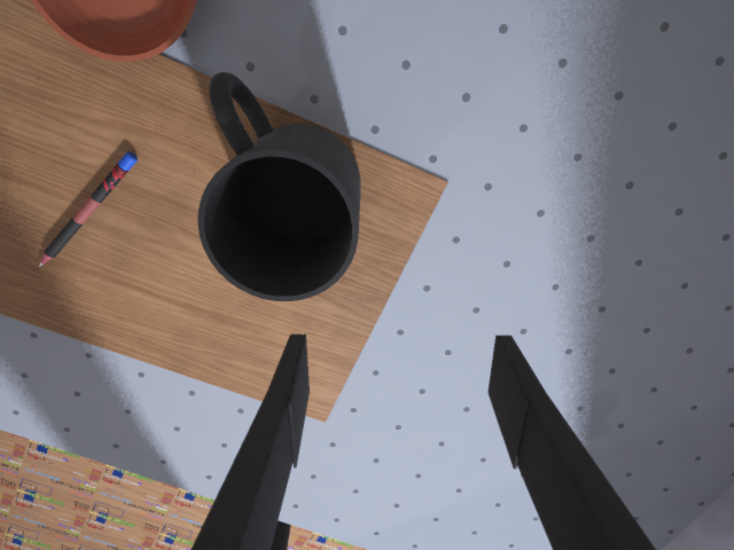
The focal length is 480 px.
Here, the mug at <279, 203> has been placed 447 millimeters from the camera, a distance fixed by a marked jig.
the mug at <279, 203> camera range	447 millimeters
